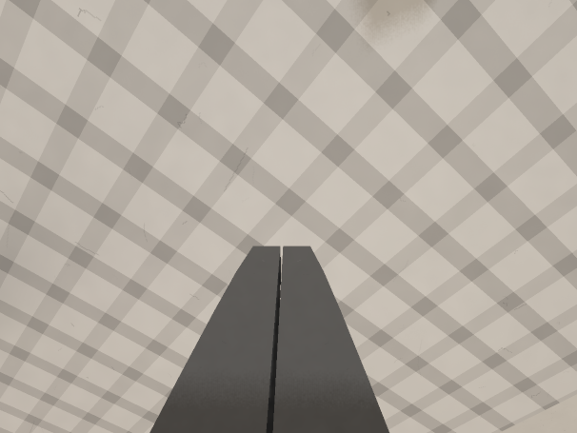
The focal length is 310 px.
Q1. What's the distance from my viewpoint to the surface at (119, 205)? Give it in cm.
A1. 19.7 cm

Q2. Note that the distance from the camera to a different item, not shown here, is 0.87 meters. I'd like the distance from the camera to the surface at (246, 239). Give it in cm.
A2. 20.6 cm

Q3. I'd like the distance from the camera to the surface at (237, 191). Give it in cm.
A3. 19.1 cm

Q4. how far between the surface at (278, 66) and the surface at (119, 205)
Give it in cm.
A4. 13 cm

